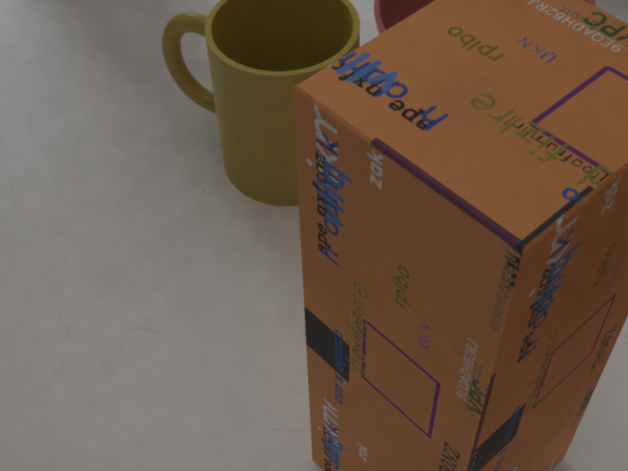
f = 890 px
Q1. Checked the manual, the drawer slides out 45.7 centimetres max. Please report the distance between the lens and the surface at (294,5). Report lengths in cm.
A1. 44.8 centimetres.

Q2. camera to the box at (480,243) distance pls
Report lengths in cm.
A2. 18.9 centimetres.

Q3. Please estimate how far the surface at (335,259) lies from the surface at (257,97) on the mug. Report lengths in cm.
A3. 17.6 centimetres.

